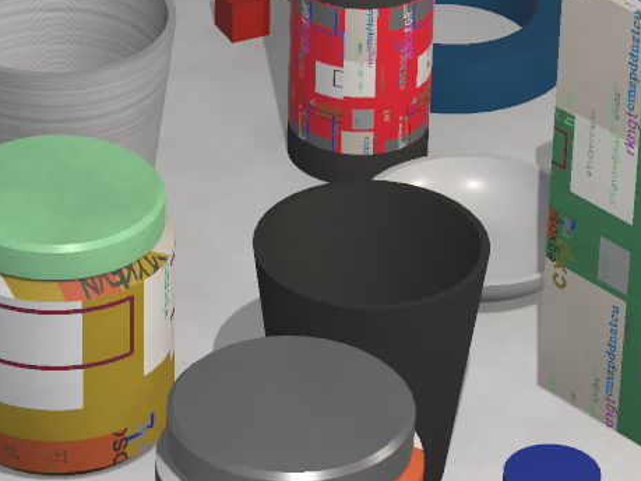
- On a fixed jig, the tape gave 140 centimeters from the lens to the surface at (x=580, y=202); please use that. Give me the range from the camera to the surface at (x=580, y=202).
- 140 centimeters
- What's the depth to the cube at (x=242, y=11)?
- 166 centimeters
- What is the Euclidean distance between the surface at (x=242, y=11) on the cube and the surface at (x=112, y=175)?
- 29 centimeters
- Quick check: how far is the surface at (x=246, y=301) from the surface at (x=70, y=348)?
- 15 centimeters
